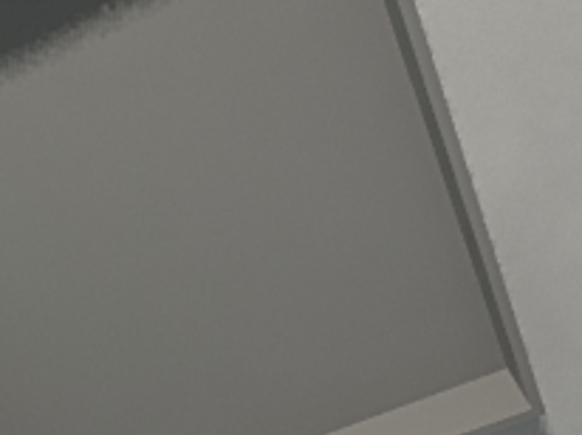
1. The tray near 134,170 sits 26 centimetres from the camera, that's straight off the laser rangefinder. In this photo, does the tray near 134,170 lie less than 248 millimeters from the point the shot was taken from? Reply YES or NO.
NO.
